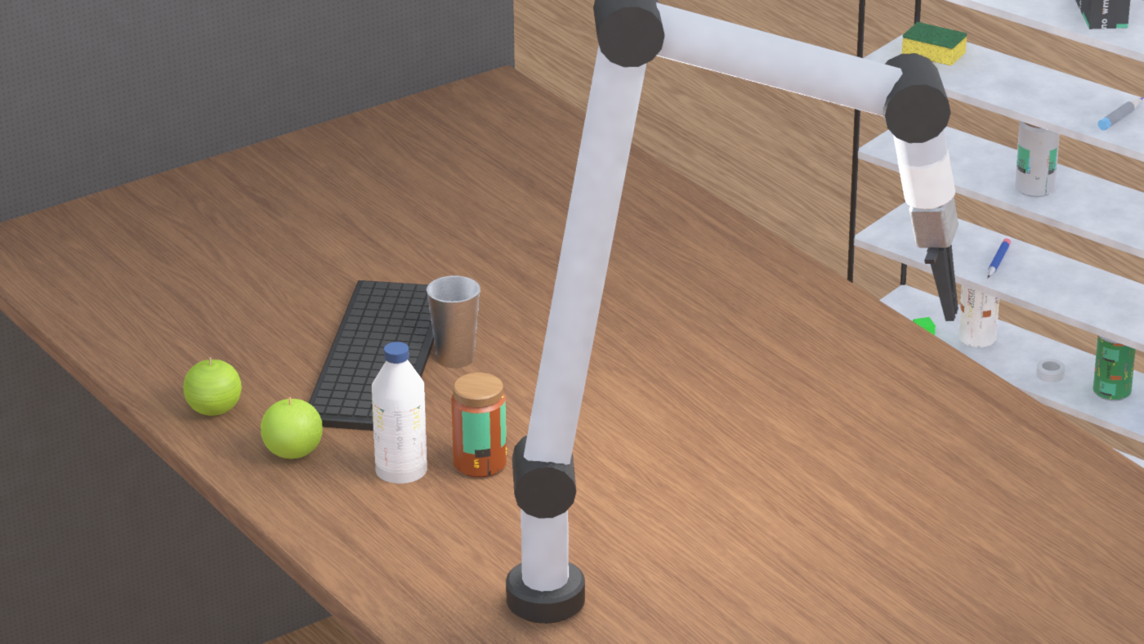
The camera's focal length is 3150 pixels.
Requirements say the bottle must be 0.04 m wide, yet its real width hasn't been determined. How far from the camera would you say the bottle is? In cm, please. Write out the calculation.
Real size ≈ 6.3 cm
Endpoints: (372, 413), (424, 411)
Size in pixels = √((424 - 372)² + (413 - 411)²) = 52 px
Depth = focal length × real size / size in pixels = 3150 × 6.3 / 52 = 381.6 cm
